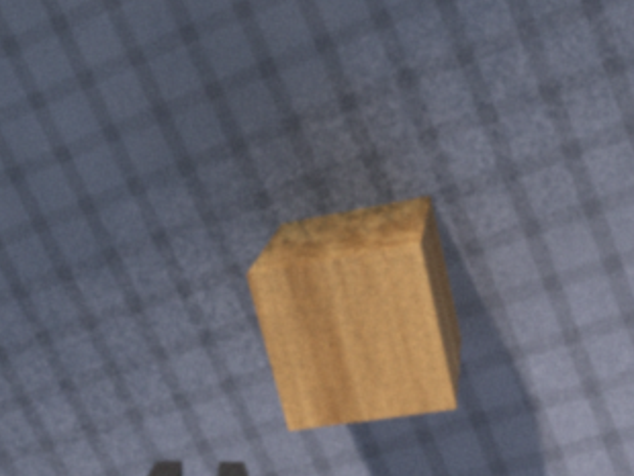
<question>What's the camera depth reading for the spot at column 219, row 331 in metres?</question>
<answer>0.299 meters</answer>
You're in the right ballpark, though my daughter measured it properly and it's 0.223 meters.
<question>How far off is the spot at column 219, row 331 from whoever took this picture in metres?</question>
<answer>0.223 meters</answer>
